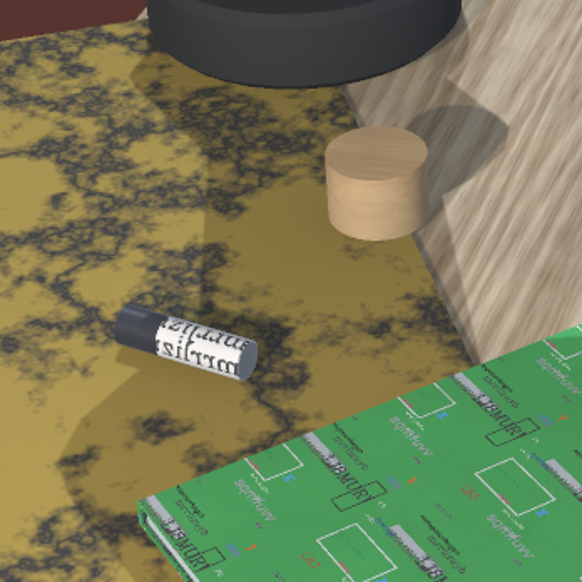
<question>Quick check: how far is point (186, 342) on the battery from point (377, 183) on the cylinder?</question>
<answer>10.1 cm</answer>
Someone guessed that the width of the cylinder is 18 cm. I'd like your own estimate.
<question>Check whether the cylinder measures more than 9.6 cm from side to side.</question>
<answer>no</answer>
